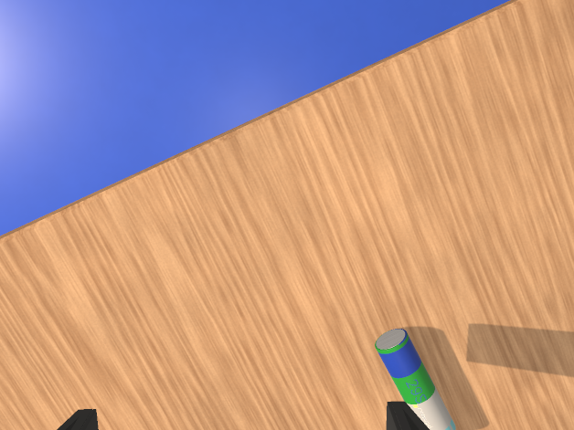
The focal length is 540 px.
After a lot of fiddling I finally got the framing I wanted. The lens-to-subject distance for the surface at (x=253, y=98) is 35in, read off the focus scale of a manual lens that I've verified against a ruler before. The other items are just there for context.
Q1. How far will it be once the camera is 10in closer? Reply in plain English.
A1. That comes to 25in.

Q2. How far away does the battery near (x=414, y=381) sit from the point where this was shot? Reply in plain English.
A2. It's 7.5in away.

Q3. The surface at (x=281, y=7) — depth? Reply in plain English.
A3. It's 33.8in away.

